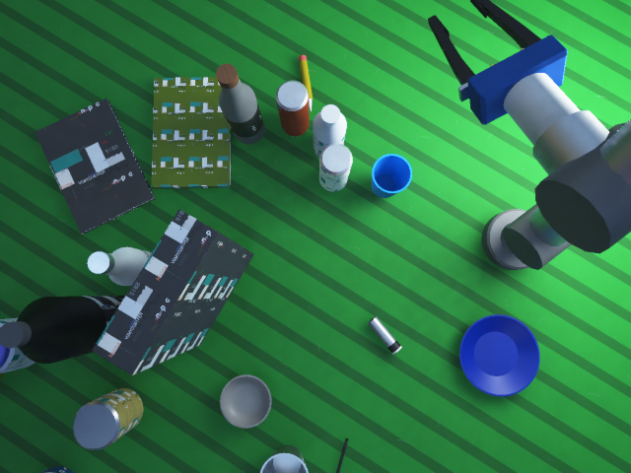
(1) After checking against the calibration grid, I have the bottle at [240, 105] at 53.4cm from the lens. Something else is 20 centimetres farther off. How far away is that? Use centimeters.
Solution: 73.4 centimetres
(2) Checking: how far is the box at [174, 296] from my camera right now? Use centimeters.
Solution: 39.3 centimetres
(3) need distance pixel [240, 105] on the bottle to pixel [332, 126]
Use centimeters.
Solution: 10.7 centimetres
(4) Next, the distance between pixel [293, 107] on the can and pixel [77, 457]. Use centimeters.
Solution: 51.1 centimetres
